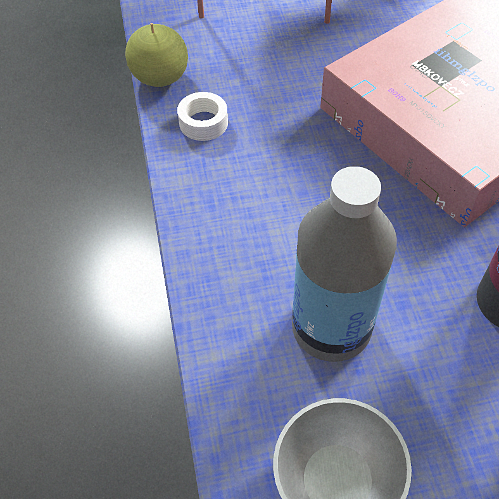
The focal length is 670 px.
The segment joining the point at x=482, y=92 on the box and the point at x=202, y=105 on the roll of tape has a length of 10.8 in.
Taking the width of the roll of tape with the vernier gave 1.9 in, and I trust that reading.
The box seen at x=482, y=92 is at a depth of 25.2 in.
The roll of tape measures 1.9 in across.
